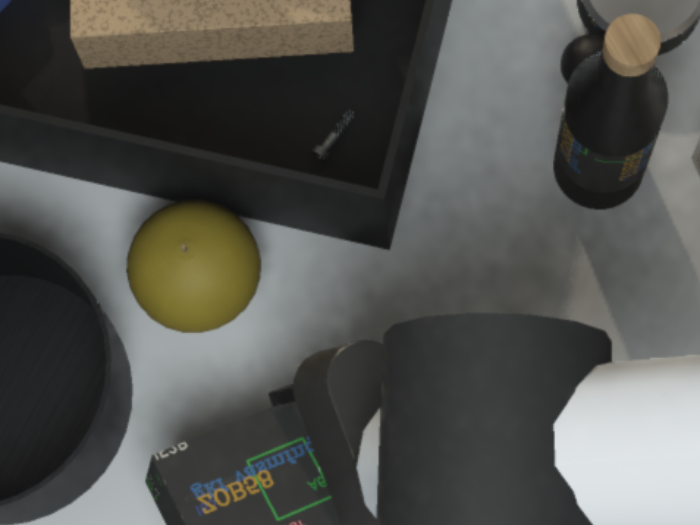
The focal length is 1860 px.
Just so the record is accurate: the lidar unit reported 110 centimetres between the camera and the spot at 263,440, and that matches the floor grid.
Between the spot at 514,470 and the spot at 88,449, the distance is 38 centimetres.
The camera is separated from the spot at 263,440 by 110 centimetres.
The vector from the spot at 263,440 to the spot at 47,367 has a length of 19 centimetres.
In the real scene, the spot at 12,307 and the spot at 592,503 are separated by 52 centimetres, point to point.
